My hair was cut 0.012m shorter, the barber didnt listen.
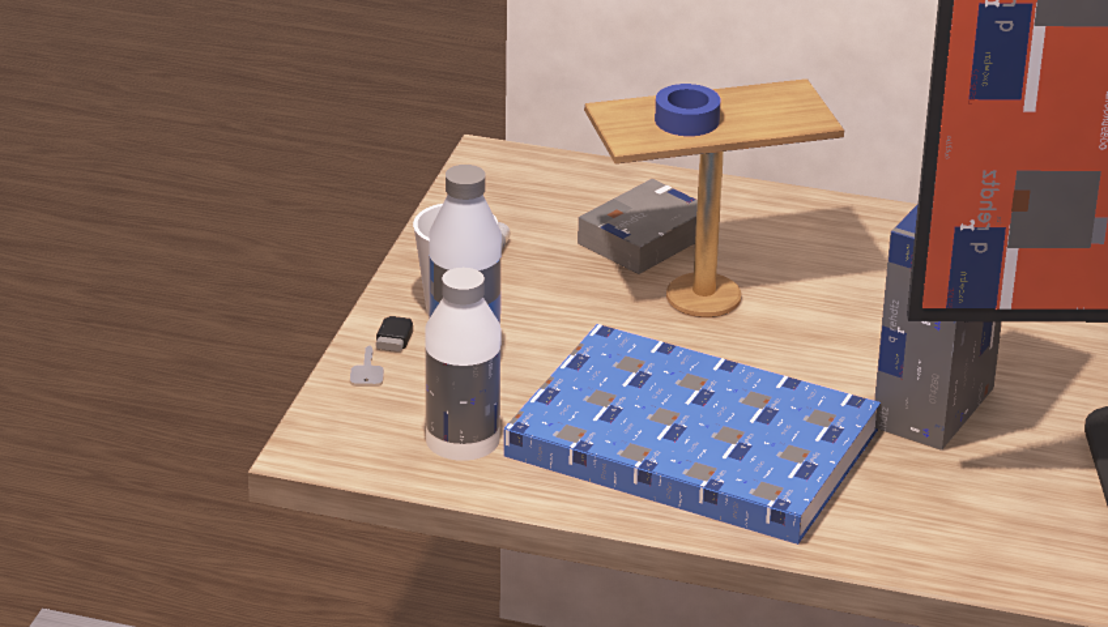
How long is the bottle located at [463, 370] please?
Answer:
Approx. 0.15m
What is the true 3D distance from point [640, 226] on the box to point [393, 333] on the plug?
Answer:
Approx. 0.24m
